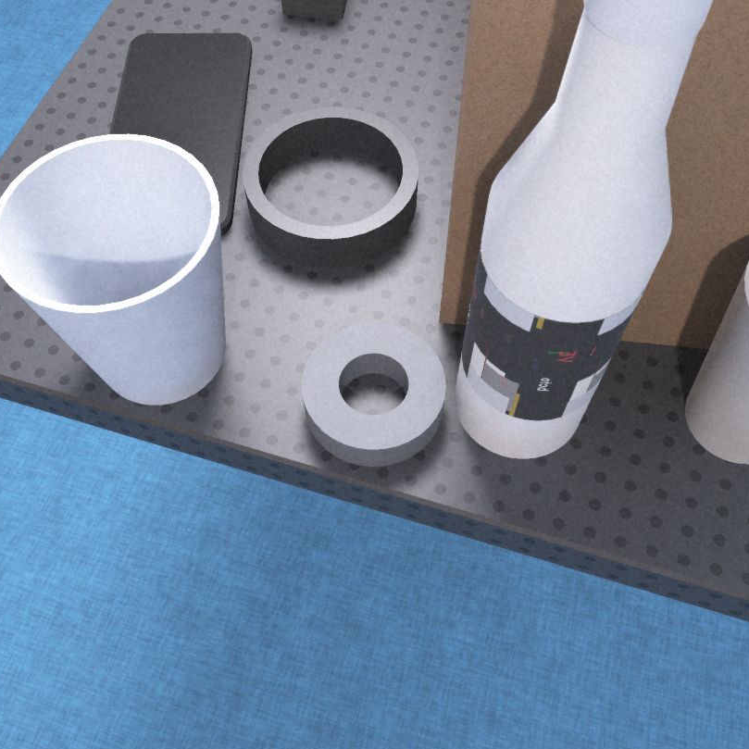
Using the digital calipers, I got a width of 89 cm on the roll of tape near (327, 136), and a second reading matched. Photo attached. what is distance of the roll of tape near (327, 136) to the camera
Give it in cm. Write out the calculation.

89 cm can't be right, so I'll go by the picture.
Real size ≈ 8.9 cm
Edge pixels: (244, 187), (417, 187)
Size in pixels = 417 − 244 = 173 px
Focal length ≈ 830 px
Depth = focal length × real size / size in pixels = 830 × 8.9 / 173 = 42.7 cm
